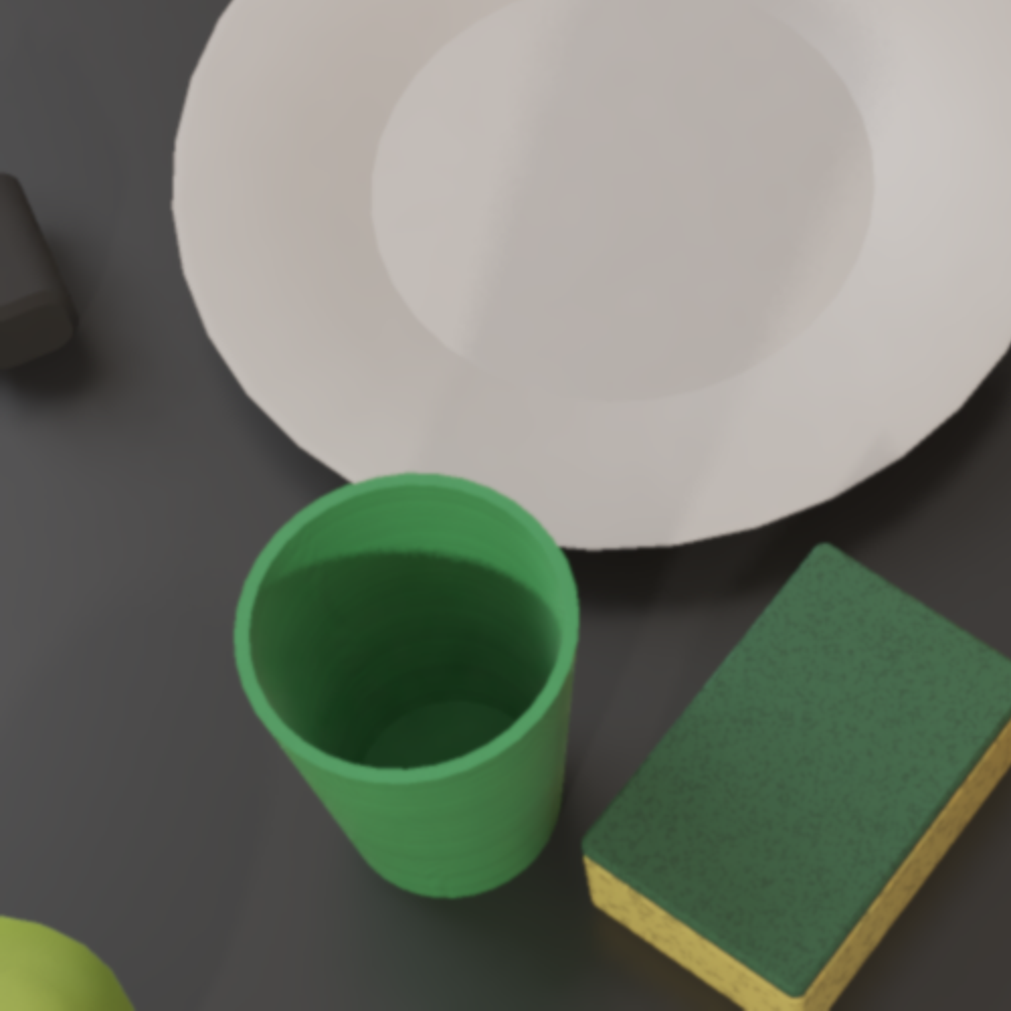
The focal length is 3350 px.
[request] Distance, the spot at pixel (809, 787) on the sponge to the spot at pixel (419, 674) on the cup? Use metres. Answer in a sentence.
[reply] In the real scene, the spot at pixel (809, 787) on the sponge and the spot at pixel (419, 674) on the cup are separated by 0.101 meters, point to point.
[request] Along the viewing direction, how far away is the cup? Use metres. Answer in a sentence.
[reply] The depth of the cup is 0.791 meters.
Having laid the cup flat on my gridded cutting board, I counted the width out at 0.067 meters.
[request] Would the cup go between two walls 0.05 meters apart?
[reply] no
